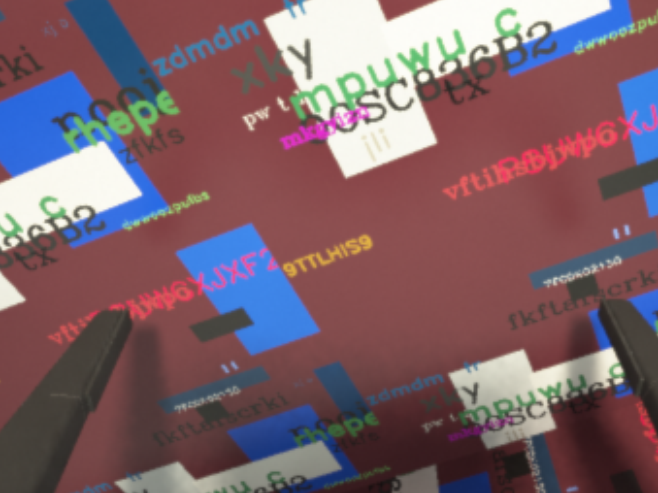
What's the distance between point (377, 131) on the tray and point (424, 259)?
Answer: 30 mm
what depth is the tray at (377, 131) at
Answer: 108 mm
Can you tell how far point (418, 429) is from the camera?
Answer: 155 mm
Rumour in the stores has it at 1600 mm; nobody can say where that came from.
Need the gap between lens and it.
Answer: 155 mm
